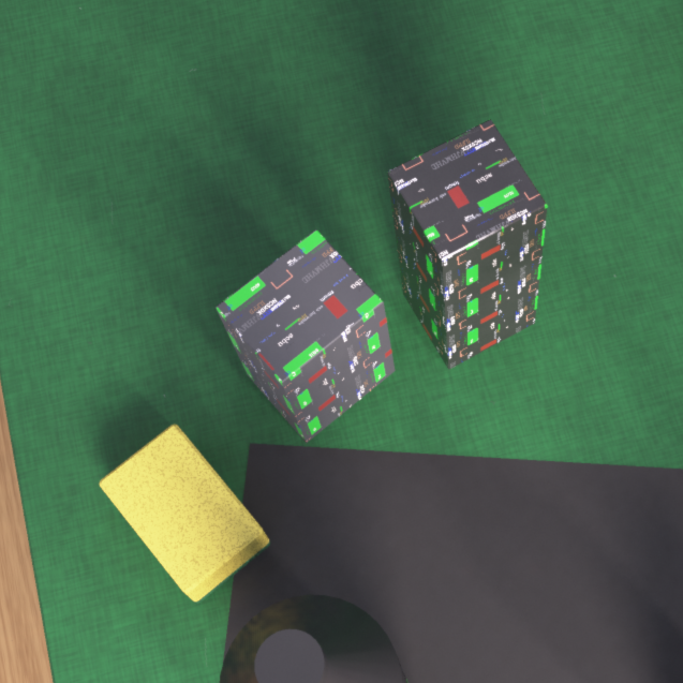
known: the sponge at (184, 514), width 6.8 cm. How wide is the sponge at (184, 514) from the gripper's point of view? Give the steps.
Physical size = 6.8 cm, as given
There's nothing to calculate: the width is 6.8 cm.
